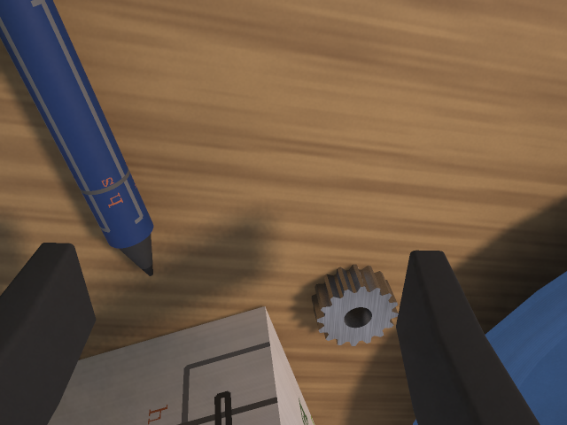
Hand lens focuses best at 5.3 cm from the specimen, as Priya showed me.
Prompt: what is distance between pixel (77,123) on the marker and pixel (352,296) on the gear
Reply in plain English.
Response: It comes to 8.8 cm.

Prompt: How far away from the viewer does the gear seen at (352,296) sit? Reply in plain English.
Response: Looks like 15 cm.

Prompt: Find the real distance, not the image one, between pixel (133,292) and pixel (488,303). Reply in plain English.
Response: About 11.7 cm apart.

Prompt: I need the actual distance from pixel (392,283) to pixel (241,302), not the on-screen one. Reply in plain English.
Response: I'd say 4.9 cm.

